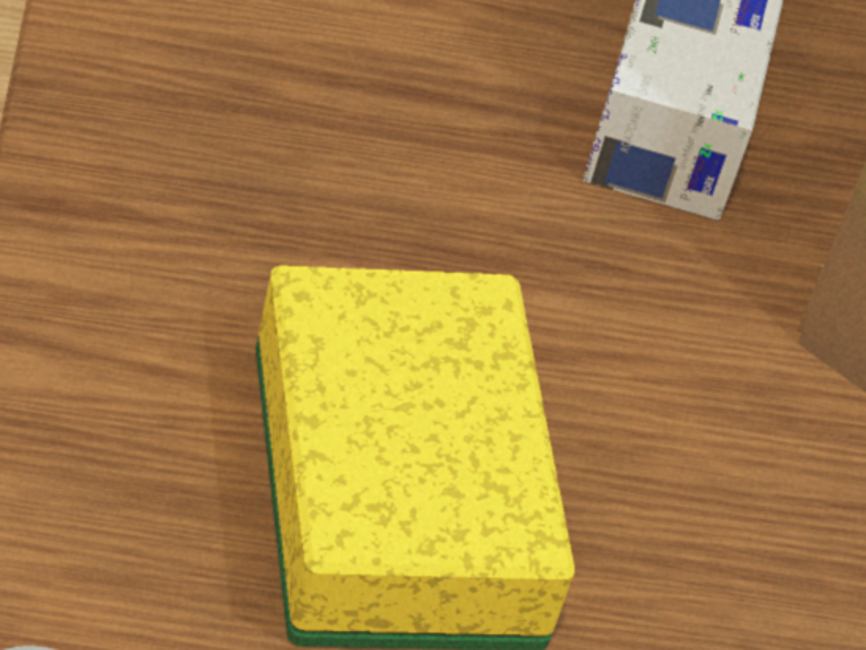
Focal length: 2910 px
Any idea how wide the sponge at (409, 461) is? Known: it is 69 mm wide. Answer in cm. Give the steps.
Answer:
Real size ≈ 6.9 cm, as given
Answer: 6.9 cm
